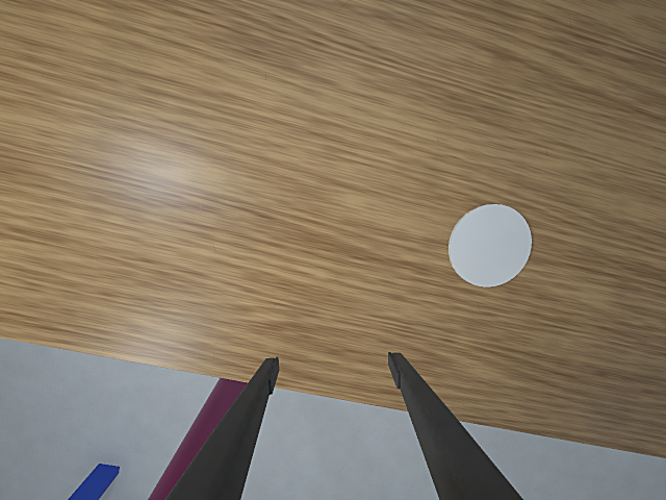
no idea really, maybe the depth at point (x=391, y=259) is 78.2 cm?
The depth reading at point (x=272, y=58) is 24.2 cm.
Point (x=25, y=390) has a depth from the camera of 114.6 cm.
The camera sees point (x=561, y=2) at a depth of 24.6 cm.
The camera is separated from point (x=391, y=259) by 27.6 cm.
